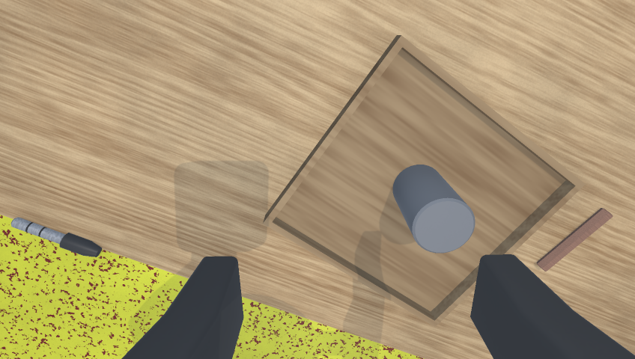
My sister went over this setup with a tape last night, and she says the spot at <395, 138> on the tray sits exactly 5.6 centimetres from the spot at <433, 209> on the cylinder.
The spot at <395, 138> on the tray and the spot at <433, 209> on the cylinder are 5.6 centimetres apart.
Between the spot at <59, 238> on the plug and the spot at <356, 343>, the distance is 21.7 centimetres.
